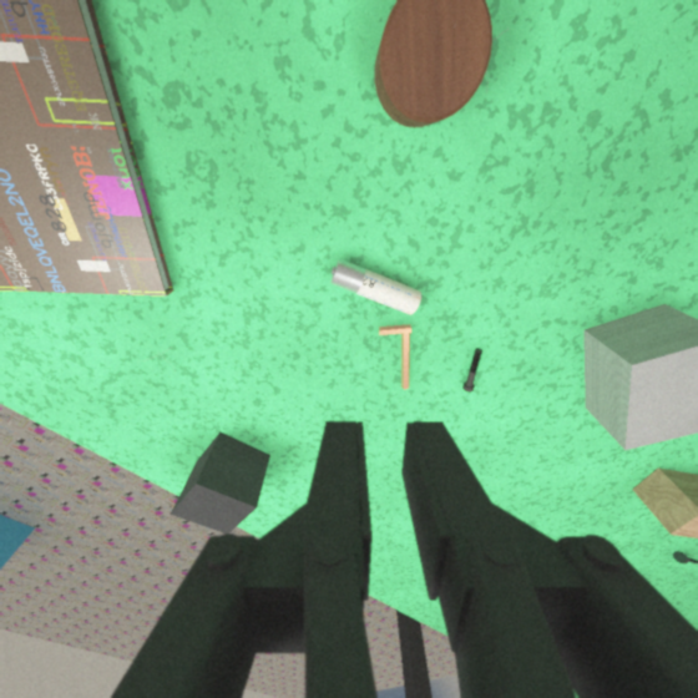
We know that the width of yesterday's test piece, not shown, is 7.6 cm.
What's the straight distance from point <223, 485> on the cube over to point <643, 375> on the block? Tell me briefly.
Roughly 26.6 cm in a straight line.
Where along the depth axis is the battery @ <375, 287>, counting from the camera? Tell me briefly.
That's 16.5 cm.
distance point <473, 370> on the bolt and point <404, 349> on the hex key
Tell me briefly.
I'd say 5 cm.
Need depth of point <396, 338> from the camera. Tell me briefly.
Approximately 19.9 cm.
